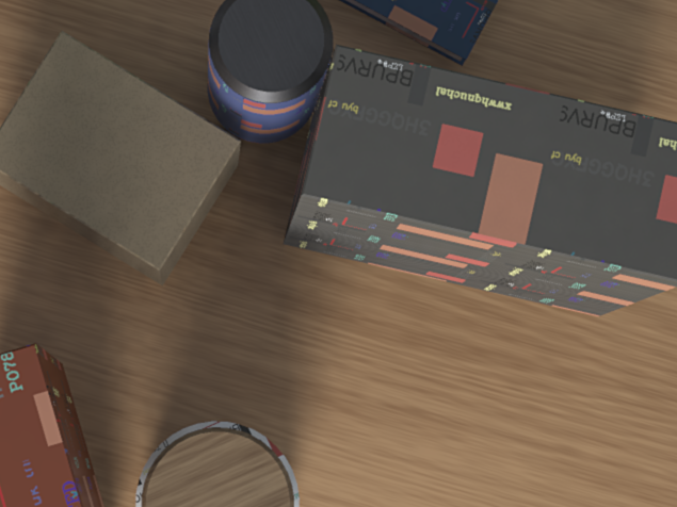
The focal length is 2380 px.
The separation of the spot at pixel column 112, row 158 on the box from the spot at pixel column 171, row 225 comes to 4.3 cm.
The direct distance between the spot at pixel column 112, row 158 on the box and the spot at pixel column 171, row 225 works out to 4.3 cm.
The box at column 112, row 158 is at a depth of 114.2 cm.
